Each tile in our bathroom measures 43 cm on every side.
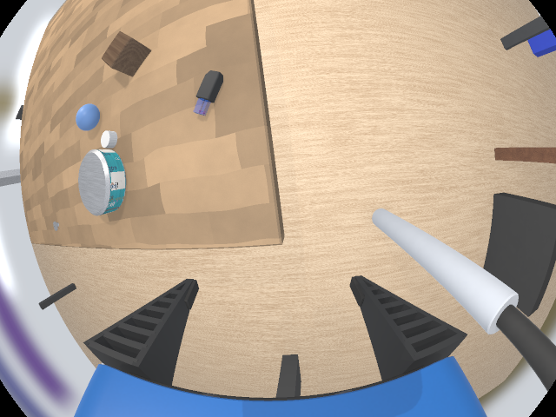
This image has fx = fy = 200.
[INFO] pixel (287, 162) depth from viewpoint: 89.6 cm.
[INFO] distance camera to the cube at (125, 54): 14 cm.
